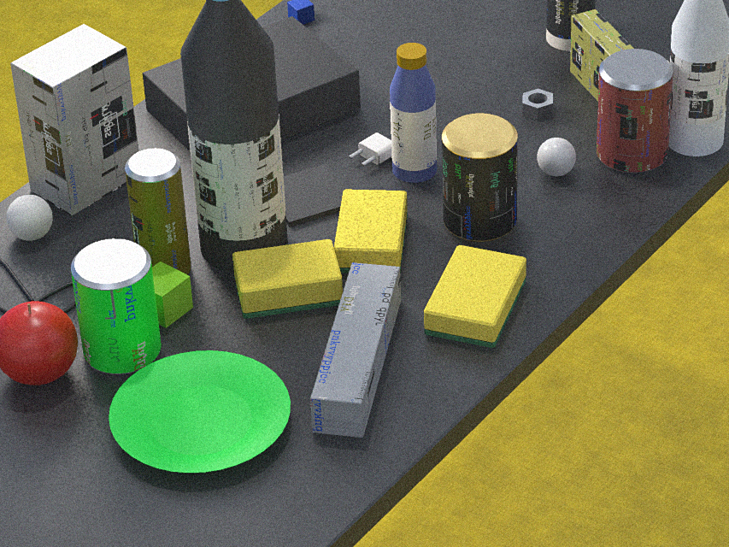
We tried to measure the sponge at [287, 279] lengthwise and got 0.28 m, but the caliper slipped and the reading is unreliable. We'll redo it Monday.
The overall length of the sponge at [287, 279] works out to 0.1 m.
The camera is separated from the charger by 2.37 m.
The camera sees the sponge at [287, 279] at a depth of 2.18 m.
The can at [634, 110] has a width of 0.07 m.
